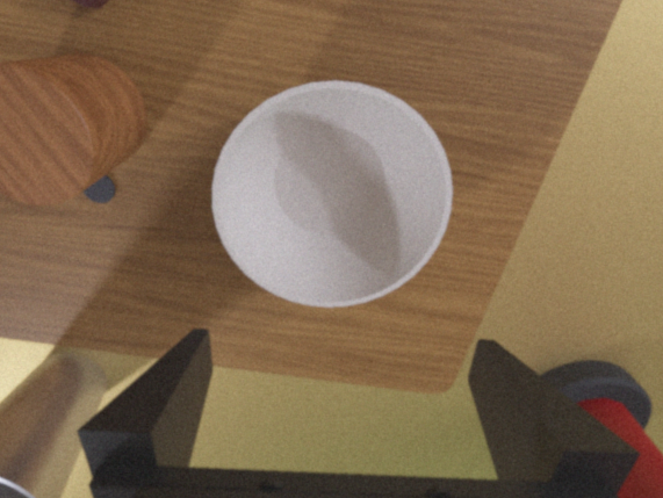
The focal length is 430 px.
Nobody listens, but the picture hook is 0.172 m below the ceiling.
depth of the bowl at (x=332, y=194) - 0.249 m.
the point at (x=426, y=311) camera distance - 0.294 m.
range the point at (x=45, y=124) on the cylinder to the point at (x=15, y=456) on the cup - 0.184 m.
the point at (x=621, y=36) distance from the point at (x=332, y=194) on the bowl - 0.162 m.
